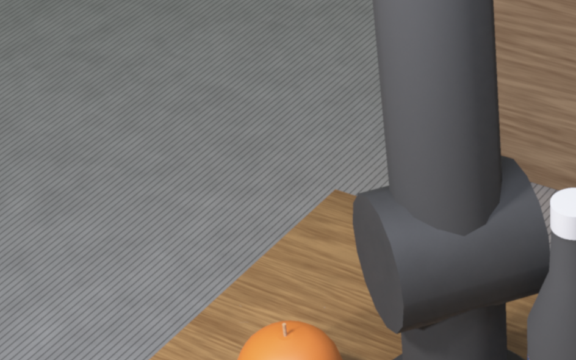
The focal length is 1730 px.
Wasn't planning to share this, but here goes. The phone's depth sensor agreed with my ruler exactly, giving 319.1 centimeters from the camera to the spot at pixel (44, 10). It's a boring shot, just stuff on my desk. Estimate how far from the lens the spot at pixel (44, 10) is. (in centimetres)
319.1 centimeters.
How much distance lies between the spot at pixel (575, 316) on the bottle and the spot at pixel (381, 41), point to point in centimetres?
20.5 centimeters.
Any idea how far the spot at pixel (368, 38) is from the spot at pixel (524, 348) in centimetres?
175.9 centimeters.
